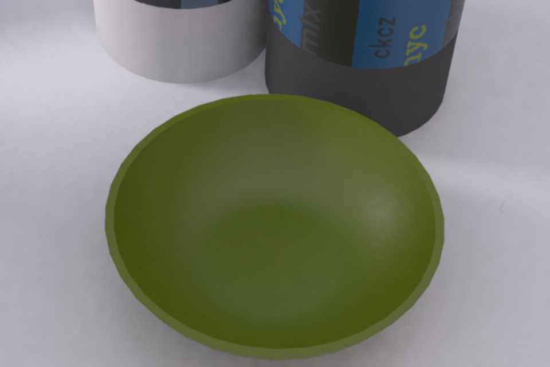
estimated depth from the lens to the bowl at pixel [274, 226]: 0.42 m.
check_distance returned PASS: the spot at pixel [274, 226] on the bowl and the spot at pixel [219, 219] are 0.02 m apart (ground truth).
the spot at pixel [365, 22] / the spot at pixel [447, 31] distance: 0.04 m.
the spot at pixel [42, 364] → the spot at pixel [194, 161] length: 0.09 m.
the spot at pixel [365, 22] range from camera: 0.4 m.
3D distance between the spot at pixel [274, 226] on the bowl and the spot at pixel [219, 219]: 0.02 m.
